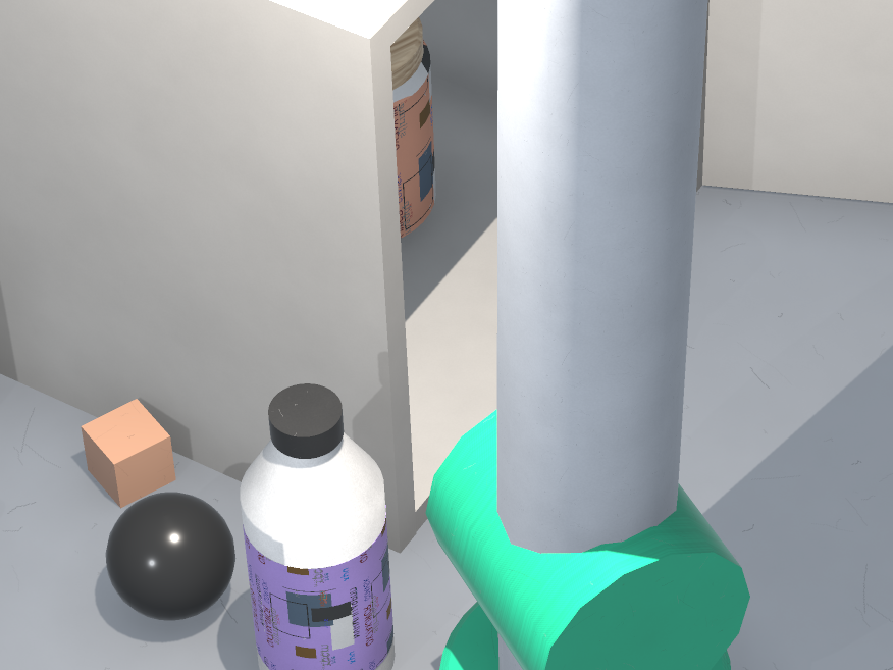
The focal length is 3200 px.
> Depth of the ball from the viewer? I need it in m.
1.39m
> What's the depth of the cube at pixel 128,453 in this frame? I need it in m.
1.45m
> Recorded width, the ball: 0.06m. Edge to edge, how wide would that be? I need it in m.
0.06m
